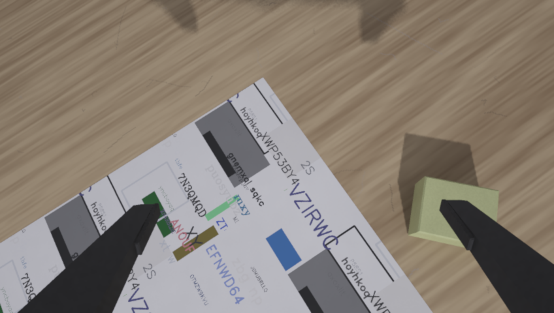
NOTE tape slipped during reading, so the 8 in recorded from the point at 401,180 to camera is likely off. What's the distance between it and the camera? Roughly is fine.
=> about 9 in
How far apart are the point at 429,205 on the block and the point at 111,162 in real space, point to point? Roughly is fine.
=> about 8 in
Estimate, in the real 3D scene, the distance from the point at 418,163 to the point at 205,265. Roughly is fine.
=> about 6 in
